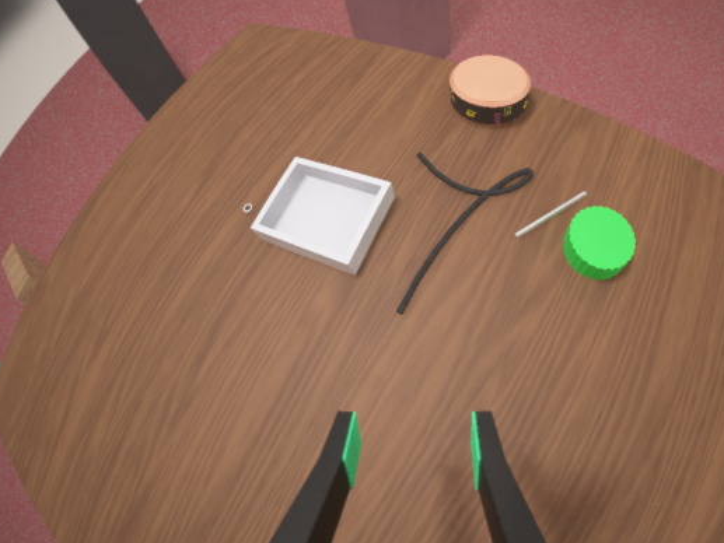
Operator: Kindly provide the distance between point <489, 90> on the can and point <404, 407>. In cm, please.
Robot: 30.5
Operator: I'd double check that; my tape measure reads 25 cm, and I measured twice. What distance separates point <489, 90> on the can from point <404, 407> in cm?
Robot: 25
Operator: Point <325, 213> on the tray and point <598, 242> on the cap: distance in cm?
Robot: 20
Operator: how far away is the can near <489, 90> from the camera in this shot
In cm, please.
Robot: 29
